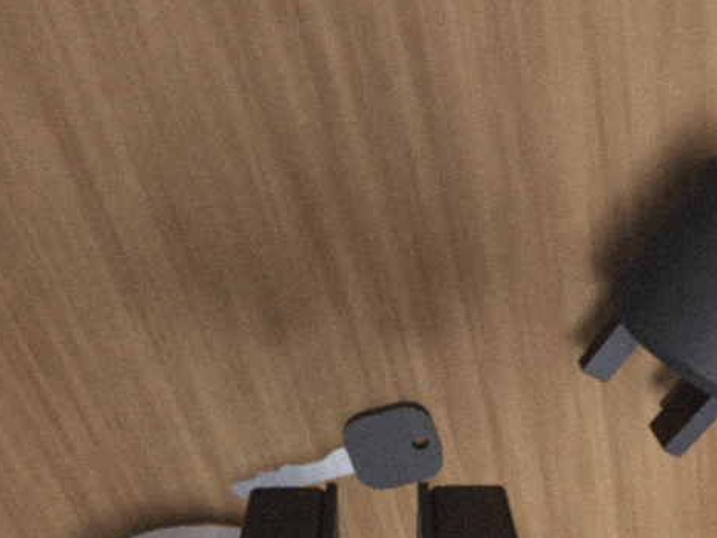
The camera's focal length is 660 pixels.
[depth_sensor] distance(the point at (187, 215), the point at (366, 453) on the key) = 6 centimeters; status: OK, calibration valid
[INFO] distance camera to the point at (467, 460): 13.9 centimeters
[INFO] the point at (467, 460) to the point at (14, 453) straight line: 9.7 centimeters
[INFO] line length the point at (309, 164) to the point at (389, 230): 1.8 centimeters
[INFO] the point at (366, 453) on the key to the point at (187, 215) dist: 6 centimeters
